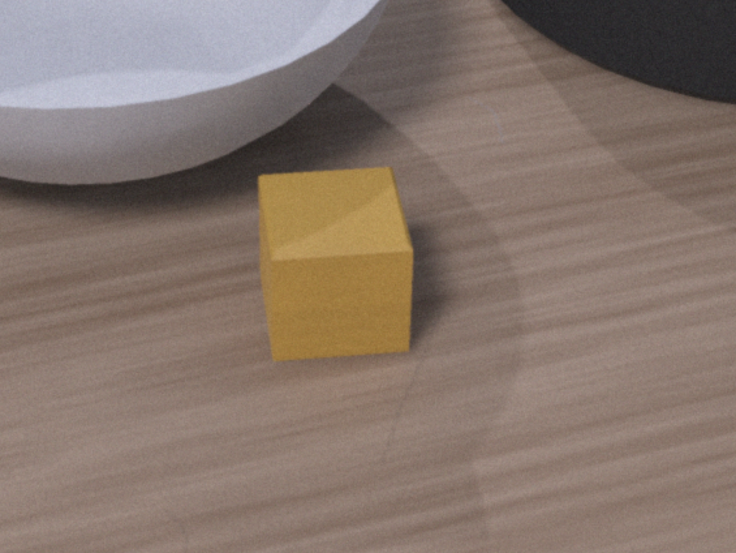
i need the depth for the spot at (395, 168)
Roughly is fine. Roughly 16 inches.
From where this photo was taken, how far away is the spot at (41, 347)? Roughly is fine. Roughly 14 inches.
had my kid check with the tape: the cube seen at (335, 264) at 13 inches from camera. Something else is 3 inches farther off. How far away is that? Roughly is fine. 16 inches.
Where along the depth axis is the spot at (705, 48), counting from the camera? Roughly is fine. Roughly 16 inches.
